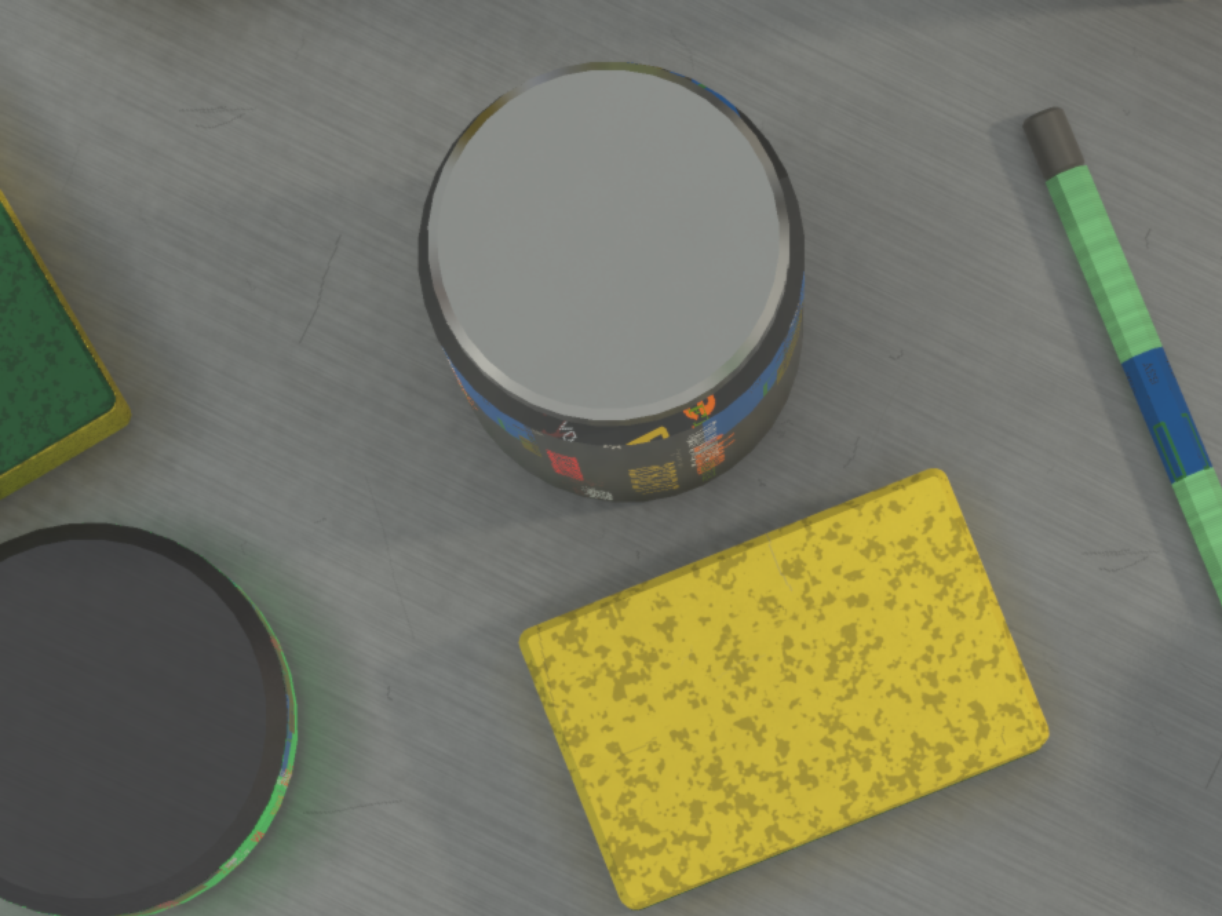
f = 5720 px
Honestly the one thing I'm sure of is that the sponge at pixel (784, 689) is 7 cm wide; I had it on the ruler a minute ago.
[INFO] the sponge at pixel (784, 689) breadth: 7 cm
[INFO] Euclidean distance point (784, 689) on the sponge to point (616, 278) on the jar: 15 cm
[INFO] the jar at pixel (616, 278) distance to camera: 120 cm
